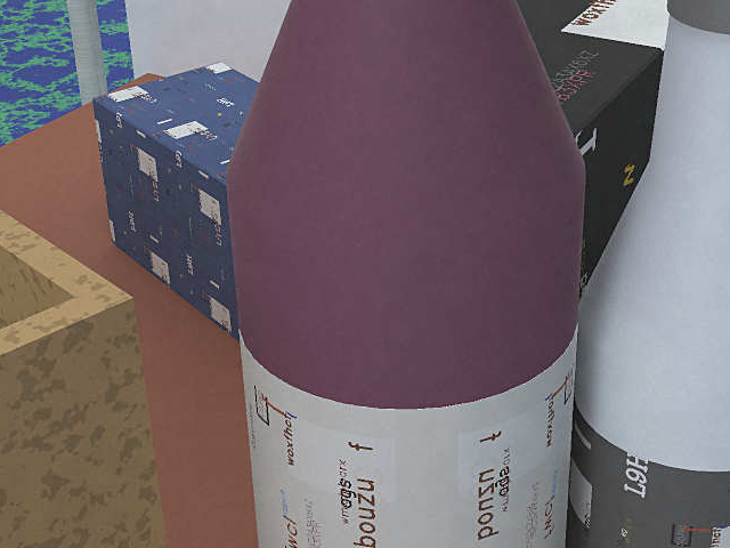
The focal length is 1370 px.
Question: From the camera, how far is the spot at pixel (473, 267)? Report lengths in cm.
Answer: 26.1 centimetres

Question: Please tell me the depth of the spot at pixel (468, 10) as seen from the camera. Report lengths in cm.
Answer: 25.4 centimetres

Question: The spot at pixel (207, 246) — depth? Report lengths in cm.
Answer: 56.6 centimetres

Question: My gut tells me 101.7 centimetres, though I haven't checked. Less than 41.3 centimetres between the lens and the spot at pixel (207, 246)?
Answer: No

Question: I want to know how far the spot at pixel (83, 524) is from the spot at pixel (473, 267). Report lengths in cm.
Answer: 10.1 centimetres

